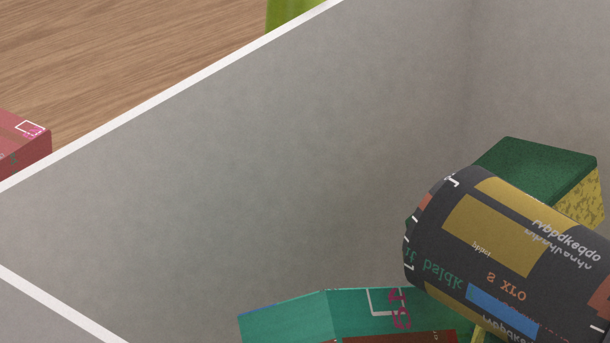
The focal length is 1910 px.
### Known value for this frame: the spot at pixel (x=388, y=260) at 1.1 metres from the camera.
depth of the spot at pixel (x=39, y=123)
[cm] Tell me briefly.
It's 302.1cm away.

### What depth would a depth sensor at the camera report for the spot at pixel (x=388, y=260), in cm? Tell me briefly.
Depth: 110cm.

